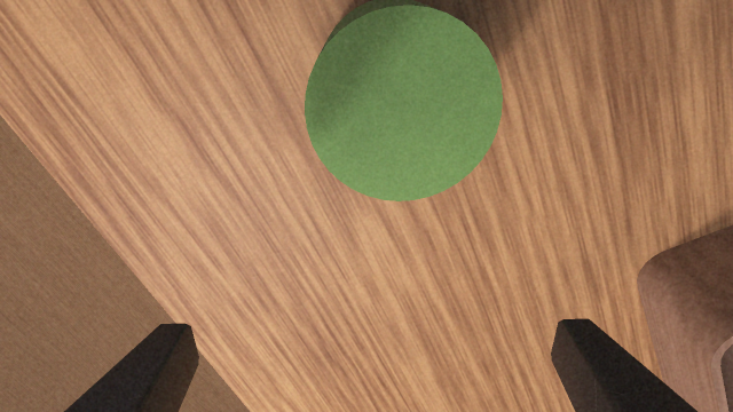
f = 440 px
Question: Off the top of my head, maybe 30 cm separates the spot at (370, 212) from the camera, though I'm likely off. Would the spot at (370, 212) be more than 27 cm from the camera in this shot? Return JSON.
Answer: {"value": false}

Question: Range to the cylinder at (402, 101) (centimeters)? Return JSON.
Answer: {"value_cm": 13.2}

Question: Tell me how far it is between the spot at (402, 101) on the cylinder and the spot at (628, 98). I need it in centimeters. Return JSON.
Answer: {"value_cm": 11.8}

